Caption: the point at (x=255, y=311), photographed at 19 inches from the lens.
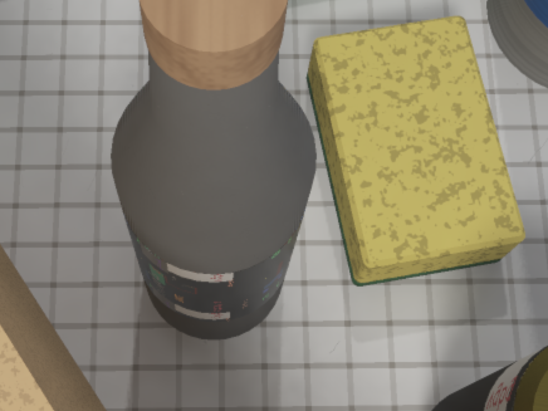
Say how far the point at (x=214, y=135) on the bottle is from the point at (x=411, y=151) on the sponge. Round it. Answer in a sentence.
The vector from the point at (x=214, y=135) on the bottle to the point at (x=411, y=151) on the sponge has a length of 10 inches.
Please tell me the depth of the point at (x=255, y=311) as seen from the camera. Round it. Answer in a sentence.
The point at (x=255, y=311) has a depth from the camera of 19 inches.
